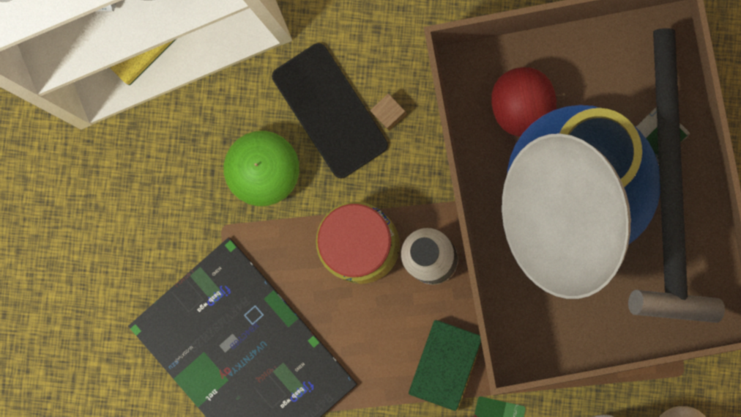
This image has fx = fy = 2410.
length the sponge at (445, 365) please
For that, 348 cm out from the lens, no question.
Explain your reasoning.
Distance ≈ 348.0 cm (from the question)
Opposite edges: (432, 402), (458, 328)
Span in the image = sqrt((458 - 432)^2 + (402 - 328)^2) = 78 px
Physical span = distance * span in the image / focal length = 348.0 * 78 / 2410 = 11.3 cm
